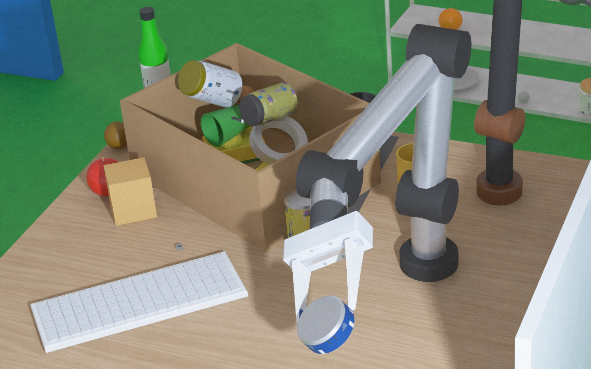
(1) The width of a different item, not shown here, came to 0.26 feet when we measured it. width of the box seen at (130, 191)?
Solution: 0.3 feet.
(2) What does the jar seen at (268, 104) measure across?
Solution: 0.2 feet.
